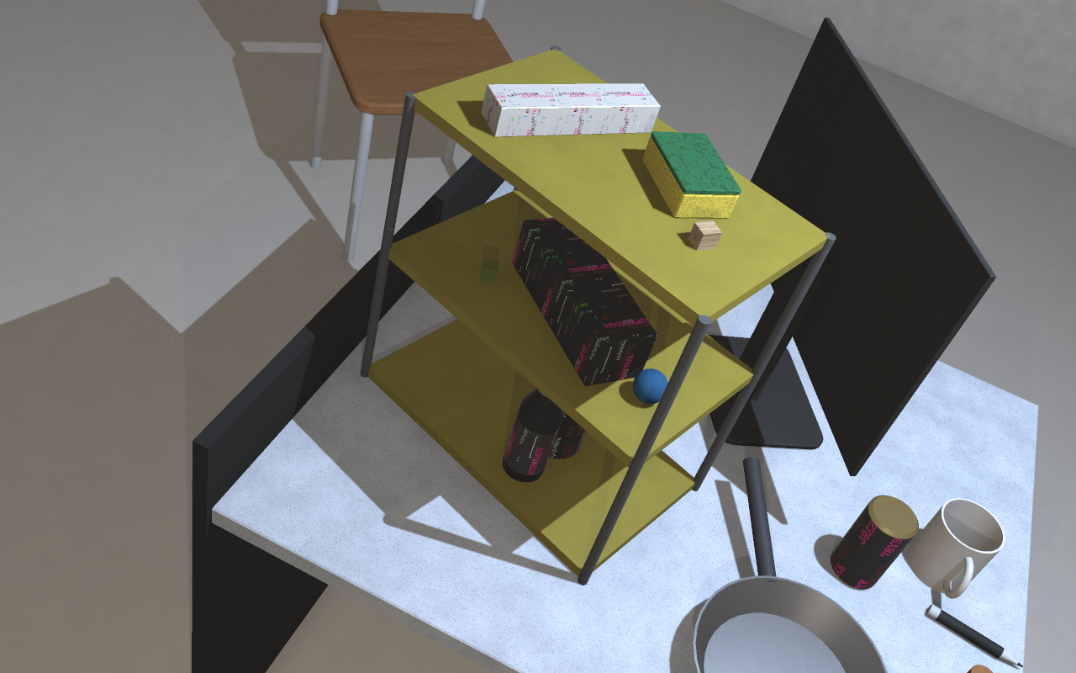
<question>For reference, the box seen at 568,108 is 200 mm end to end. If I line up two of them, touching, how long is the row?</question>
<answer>400 mm.</answer>
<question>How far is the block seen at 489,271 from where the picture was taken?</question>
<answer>1245 mm.</answer>
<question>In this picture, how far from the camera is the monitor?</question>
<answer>1276 mm.</answer>
